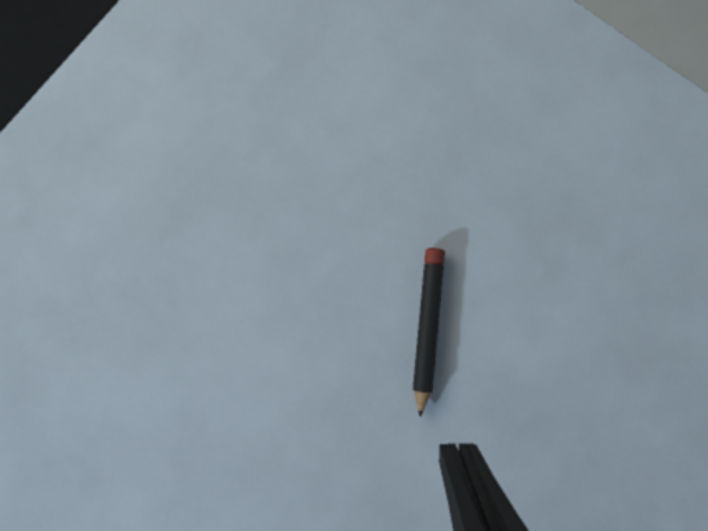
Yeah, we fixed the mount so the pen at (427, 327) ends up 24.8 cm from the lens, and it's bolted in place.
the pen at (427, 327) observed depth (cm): 24.8
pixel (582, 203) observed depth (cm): 25.7
